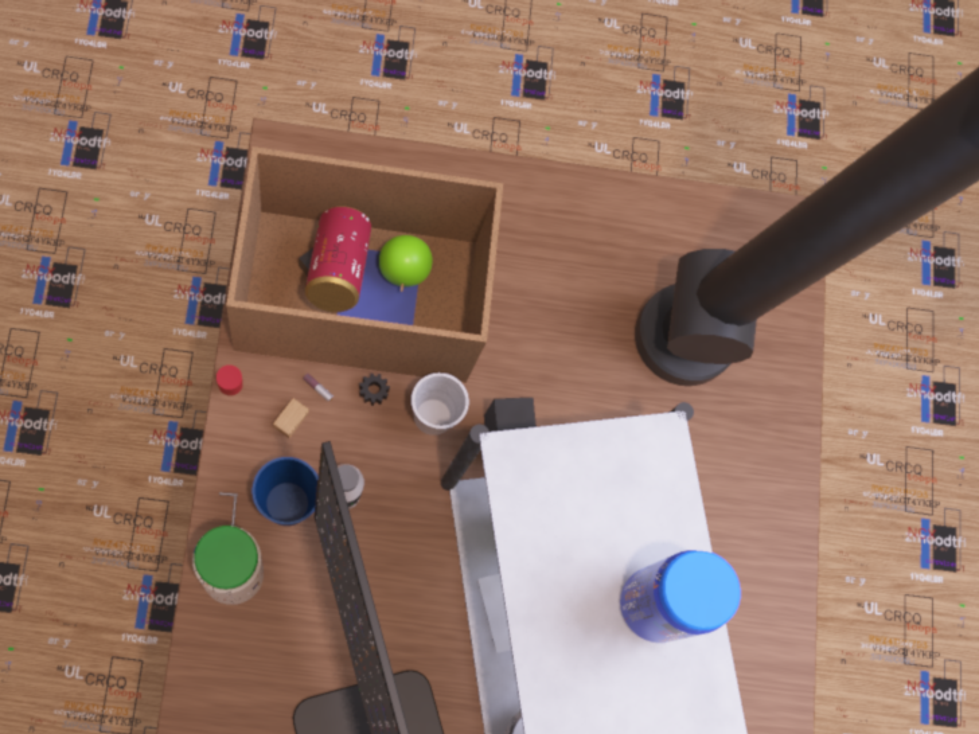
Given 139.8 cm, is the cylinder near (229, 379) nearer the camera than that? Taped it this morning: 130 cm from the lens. Yes
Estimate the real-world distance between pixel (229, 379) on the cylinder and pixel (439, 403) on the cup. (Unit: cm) 23.4 cm
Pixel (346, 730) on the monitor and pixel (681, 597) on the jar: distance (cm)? 43.8 cm
